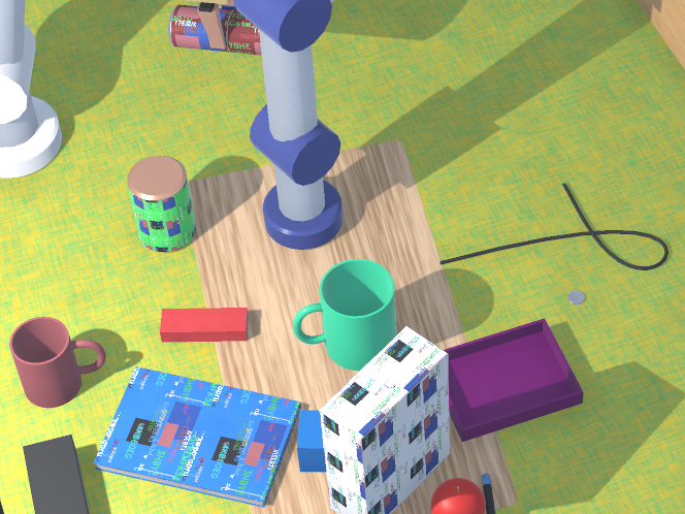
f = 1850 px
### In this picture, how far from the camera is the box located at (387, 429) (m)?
Roughly 1.97 meters.

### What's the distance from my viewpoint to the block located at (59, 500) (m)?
Somewhere near 2.09 meters.

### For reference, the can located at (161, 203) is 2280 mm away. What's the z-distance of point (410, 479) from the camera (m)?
The camera is 2.09 meters from point (410, 479).

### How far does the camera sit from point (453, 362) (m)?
Depth: 2.22 meters.

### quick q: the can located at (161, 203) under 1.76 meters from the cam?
Nope.

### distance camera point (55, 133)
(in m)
2.46 meters.

